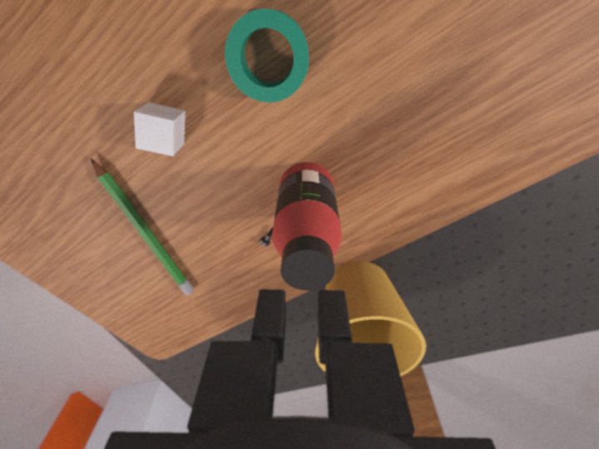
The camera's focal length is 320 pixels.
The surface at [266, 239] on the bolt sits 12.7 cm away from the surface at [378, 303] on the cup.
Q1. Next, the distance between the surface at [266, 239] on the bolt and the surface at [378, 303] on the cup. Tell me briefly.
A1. It comes to 12.7 cm.

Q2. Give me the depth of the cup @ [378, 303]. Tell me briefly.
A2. It's 29.4 cm away.

